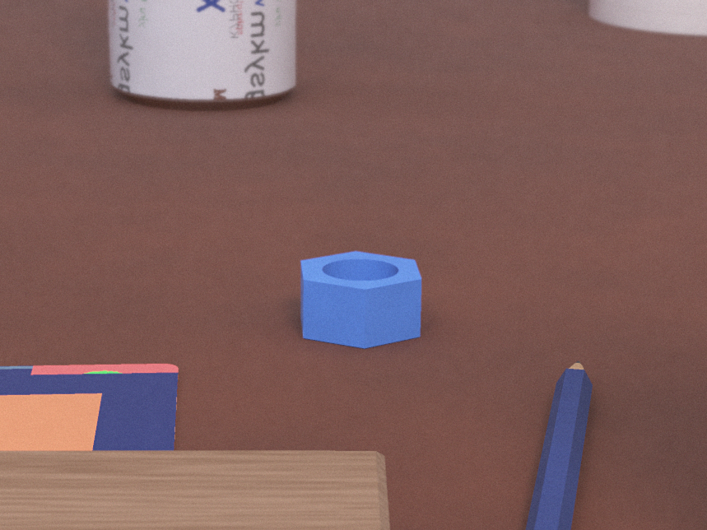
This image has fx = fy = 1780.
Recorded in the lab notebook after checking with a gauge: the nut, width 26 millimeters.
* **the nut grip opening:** 26 millimeters
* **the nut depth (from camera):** 379 millimeters
